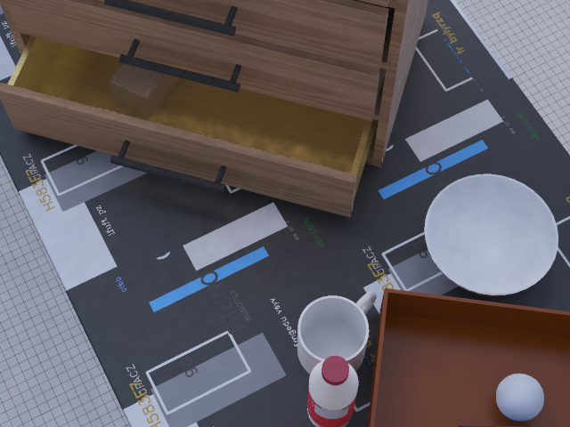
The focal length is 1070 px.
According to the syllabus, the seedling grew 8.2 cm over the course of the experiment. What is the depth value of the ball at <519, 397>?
About 126 cm.
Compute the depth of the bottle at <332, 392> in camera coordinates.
About 118.4 cm.
